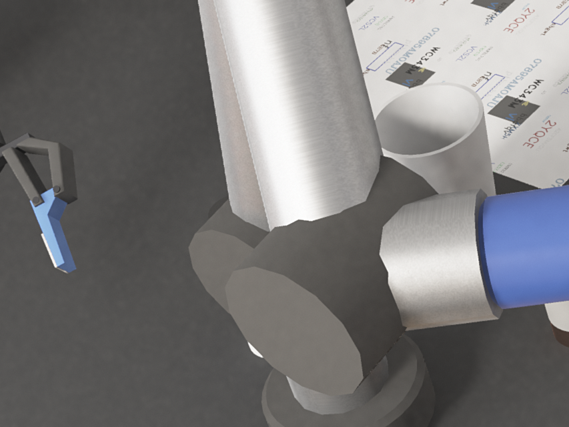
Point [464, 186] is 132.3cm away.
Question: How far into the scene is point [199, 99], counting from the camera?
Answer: approx. 157cm

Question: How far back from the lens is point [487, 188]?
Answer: approx. 134cm

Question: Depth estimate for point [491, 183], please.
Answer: approx. 134.6cm

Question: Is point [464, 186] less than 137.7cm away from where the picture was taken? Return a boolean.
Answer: true

